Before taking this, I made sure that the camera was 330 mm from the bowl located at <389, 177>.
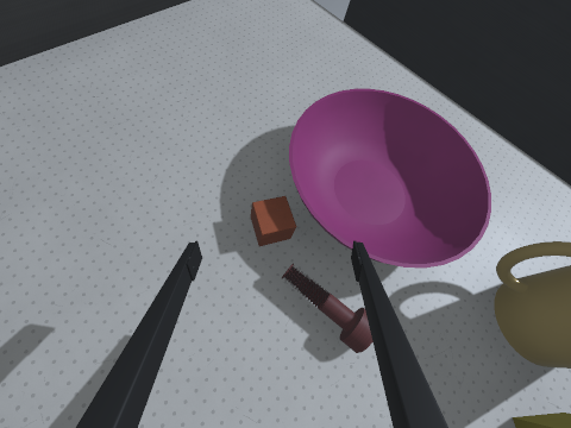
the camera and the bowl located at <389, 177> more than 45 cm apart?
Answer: No.
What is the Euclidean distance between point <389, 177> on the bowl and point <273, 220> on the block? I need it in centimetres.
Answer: 16.2 cm.
